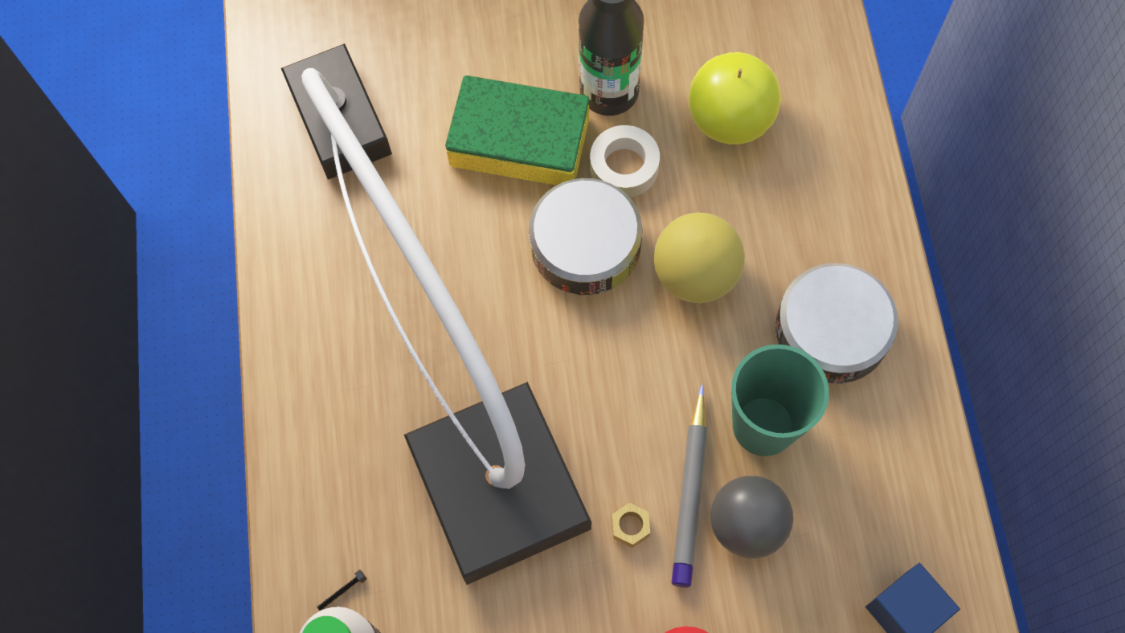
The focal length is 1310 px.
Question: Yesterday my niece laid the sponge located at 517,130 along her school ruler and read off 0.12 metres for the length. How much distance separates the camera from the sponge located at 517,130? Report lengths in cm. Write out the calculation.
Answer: Actual span ≈ 12.0 cm (as stated)
Endpoints: (452, 119), (583, 142)
Apparent span = √((583 − 452)² + (142 − 119)²) = 133 px
Distance from the camera = focal length × actual span ÷ apparent span = 1310 × 12.0 ÷ 133 = 118.2 cm
